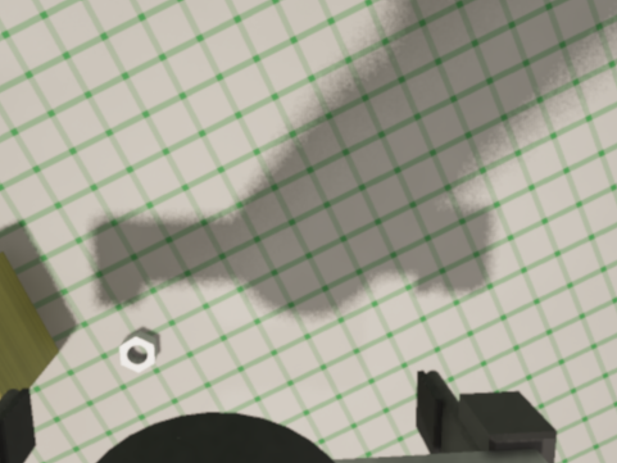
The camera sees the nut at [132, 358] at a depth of 214 millimetres.
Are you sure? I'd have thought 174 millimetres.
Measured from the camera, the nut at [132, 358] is 214 millimetres away.
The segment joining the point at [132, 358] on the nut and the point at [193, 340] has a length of 24 millimetres.
